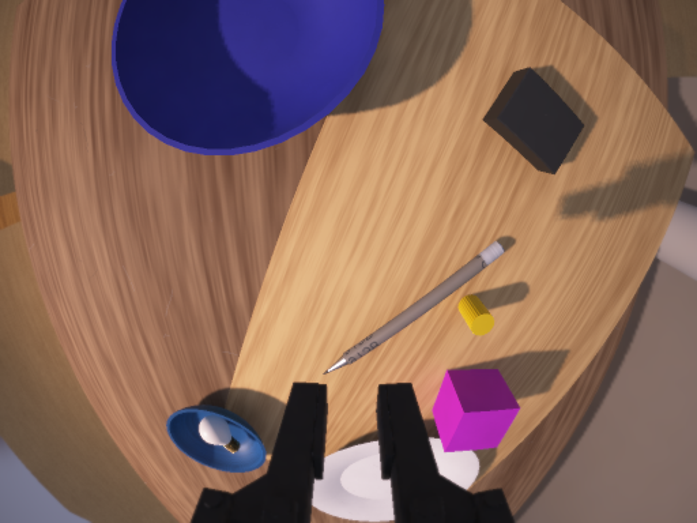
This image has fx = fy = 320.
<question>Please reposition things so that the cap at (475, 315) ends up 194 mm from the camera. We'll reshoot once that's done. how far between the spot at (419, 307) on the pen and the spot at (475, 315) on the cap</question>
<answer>~35 mm</answer>
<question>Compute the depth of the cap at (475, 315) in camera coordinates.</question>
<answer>~183 mm</answer>
